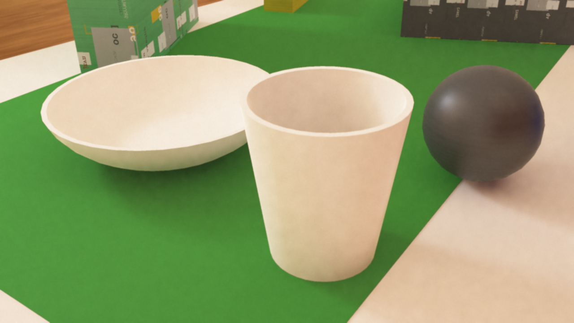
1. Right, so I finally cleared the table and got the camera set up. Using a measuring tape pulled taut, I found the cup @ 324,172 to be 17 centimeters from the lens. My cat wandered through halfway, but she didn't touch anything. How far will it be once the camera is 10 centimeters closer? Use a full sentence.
That comes to 7 centimeters.
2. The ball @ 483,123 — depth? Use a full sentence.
The depth of the ball @ 483,123 is 22.4 centimeters.
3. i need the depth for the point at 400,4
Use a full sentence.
The distance from the camera to the point at 400,4 is 51.1 centimeters.
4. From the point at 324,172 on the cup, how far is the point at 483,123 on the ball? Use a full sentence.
From the point at 324,172 on the cup to the point at 483,123 on the ball it is 8.7 centimeters.
